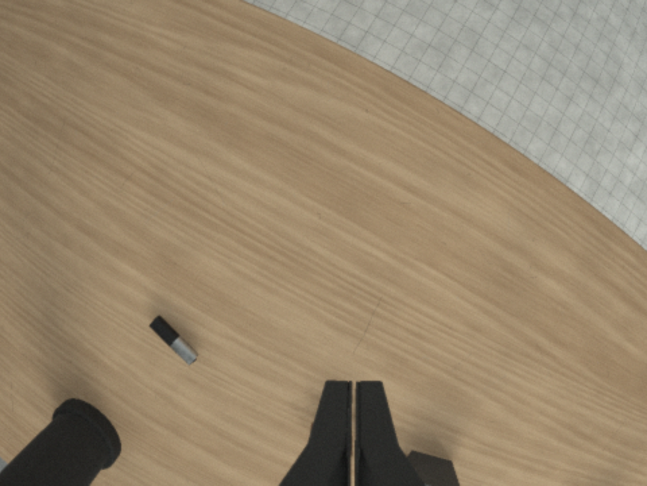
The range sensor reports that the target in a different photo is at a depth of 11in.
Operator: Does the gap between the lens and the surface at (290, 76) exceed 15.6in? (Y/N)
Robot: N
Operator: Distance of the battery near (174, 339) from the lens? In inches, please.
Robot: 12.8
